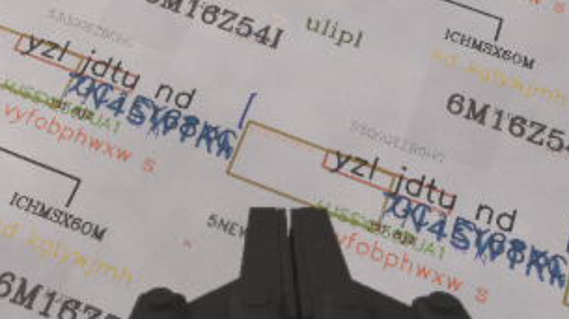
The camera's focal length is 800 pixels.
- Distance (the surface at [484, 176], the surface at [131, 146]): 91 mm.
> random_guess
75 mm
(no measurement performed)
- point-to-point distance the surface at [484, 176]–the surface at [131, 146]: 91 mm.
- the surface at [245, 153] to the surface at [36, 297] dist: 62 mm.
